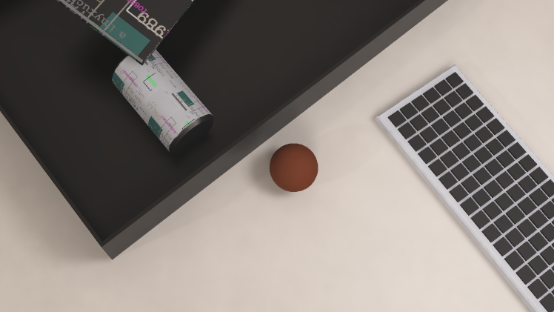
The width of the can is 6.3 cm.
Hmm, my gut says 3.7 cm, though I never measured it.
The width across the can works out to 6.3 cm.
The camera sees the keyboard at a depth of 76 cm.
